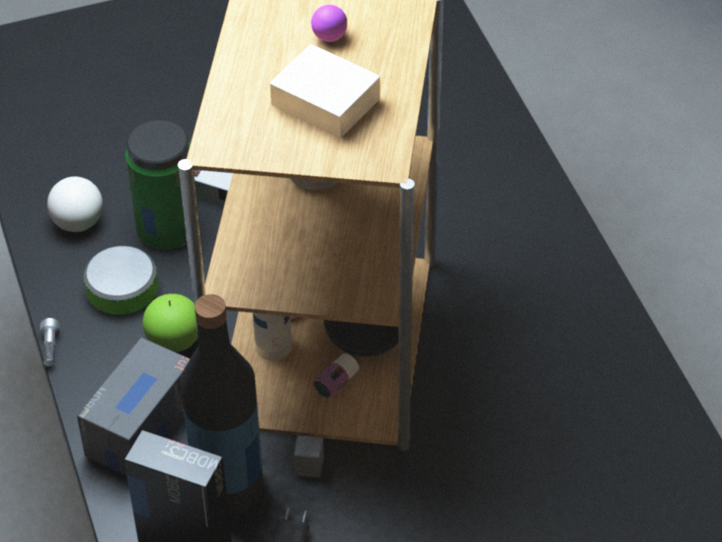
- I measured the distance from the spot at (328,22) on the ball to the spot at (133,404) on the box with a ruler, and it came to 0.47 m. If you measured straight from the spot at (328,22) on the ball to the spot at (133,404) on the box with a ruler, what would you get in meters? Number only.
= 0.47
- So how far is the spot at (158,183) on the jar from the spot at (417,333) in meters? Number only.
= 0.35
